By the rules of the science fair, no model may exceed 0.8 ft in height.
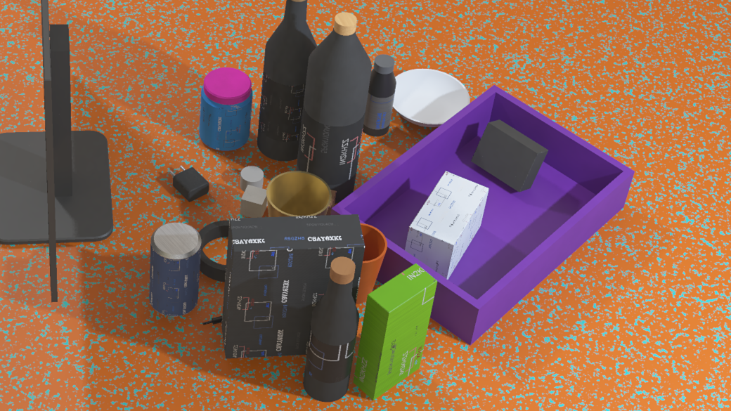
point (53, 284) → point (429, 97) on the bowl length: 2.5 ft
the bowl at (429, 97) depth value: 8.7 ft
